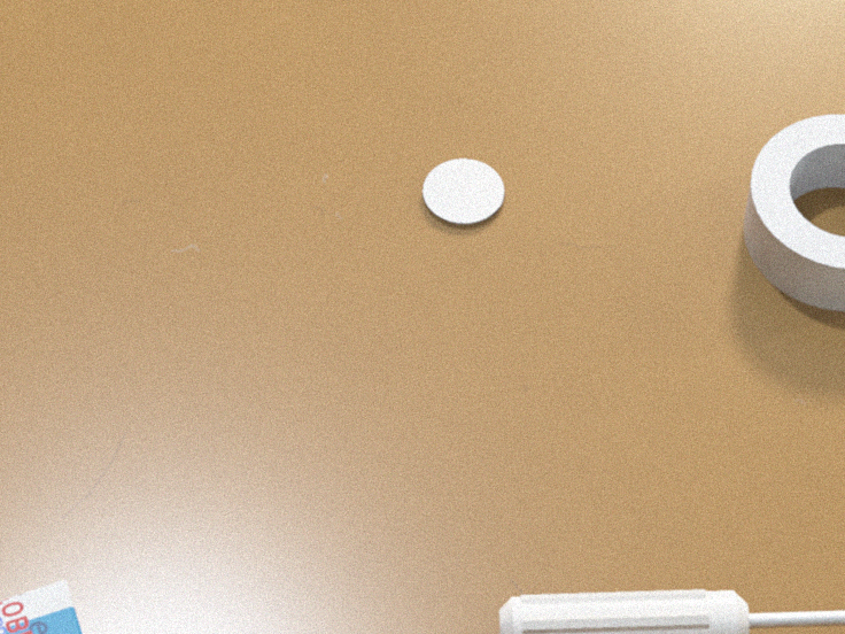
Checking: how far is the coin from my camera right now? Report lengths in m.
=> 0.631
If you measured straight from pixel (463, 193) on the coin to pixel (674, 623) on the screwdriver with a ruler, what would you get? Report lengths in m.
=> 0.147
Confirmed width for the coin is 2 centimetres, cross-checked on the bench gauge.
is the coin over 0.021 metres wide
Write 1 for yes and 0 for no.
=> 0
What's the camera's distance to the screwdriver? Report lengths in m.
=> 0.497
